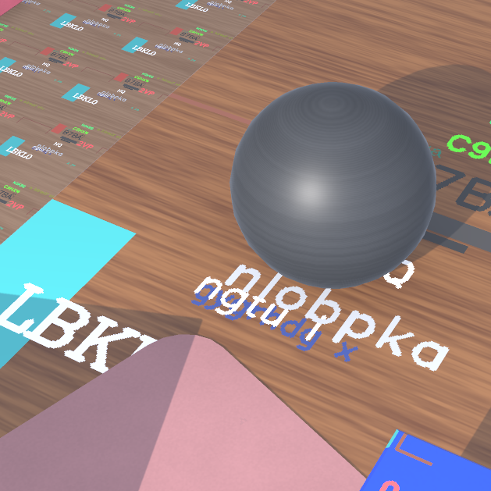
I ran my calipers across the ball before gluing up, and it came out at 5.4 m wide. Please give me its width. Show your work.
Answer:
5.4 m can't be right, so I'll go by the picture.
Distance: about 27.7 cm
Endpoints: (230, 185), (435, 185)
Apparent size = 435 - 230 = 205 px
Focal length: about 1040 px
True size = distance * apparent size / focal length = 27.7 * 205 / 1040 = 5.5 cm
